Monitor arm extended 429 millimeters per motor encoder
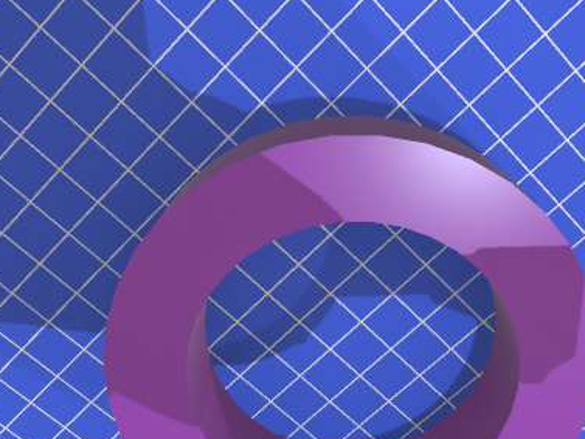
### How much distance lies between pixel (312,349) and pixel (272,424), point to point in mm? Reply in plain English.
roughly 26 millimeters

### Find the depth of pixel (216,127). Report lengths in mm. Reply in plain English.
159 millimeters from the camera.

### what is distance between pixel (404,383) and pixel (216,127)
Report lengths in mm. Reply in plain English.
Looks like 83 millimeters.

